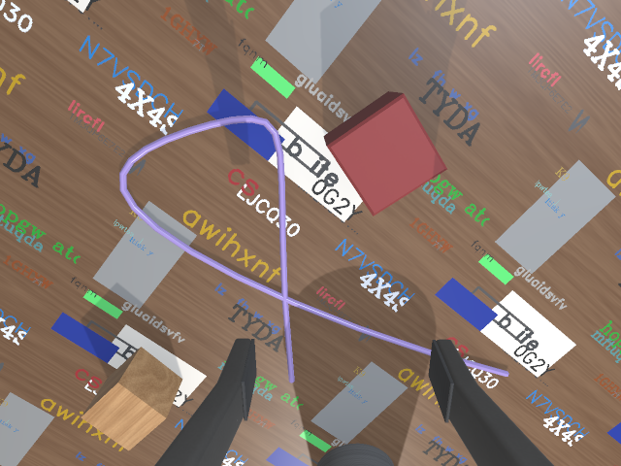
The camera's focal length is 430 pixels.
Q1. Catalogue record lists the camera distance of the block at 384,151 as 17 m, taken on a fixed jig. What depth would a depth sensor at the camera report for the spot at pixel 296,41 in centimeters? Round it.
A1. 19 centimetres

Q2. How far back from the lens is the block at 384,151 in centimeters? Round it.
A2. That 17 m doesn't fit this picture. I'd estimate 17 centimetres.

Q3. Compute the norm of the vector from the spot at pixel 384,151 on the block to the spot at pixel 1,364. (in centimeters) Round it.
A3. 24 centimetres

